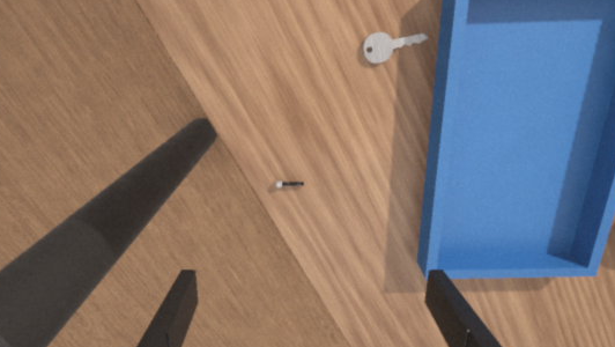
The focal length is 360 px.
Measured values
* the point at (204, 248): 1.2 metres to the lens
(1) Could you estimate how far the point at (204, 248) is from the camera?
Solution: 1.2 metres
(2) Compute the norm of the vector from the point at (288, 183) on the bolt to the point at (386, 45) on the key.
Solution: Approx. 0.119 metres
